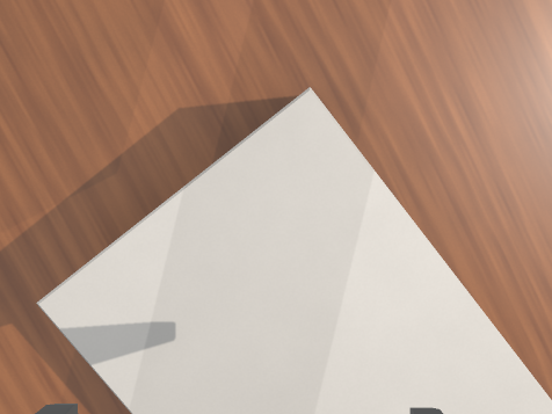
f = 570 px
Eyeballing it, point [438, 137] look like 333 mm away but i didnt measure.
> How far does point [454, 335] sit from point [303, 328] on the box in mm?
49 mm
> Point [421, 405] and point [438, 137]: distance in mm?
110 mm
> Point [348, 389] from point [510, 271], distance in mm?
103 mm
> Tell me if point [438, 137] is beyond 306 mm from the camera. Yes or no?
no
